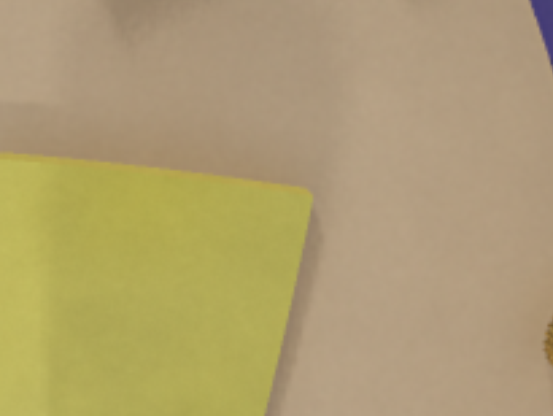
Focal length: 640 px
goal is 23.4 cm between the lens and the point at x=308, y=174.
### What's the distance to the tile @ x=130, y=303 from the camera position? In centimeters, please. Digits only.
18.5

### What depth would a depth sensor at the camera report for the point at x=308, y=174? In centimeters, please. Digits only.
19.3

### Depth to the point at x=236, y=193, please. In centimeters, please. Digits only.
18.1

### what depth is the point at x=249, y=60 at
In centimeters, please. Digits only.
18.1

